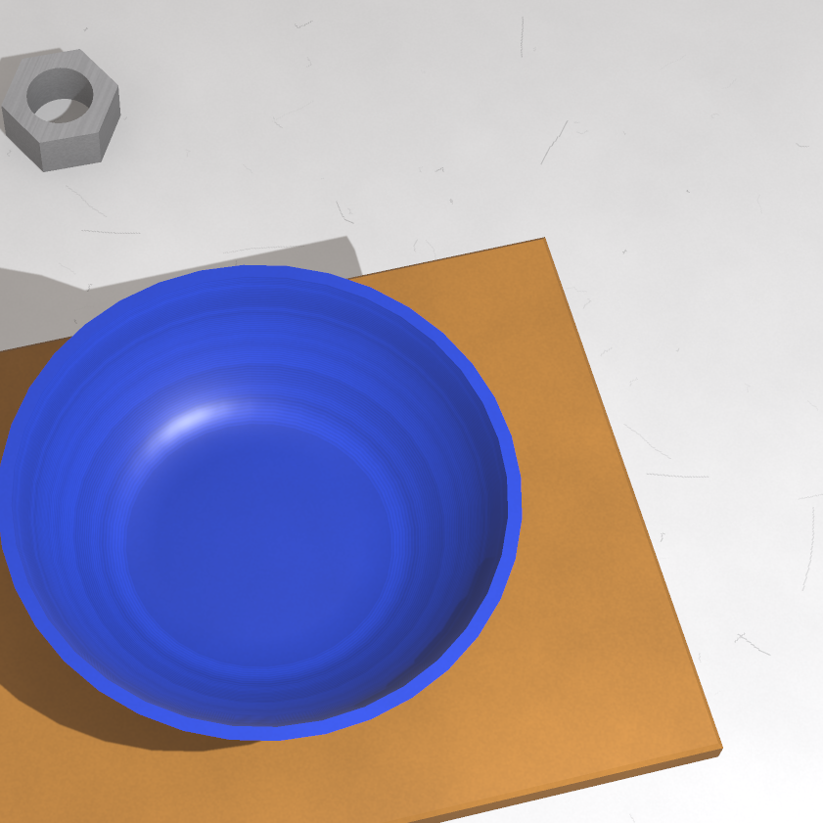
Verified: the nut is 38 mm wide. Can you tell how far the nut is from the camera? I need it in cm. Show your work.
True size = 3.8 cm (your figure)
Edges: (4, 120), (119, 101)
Size in the image = √((119 − 4)² + (120 − 101)²) = 117 px
Focal length ≈ 2340 px
Distance from the camera = focal length × true size ÷ size in the image = 2340 × 3.8 ÷ 117 = 76.0 cm
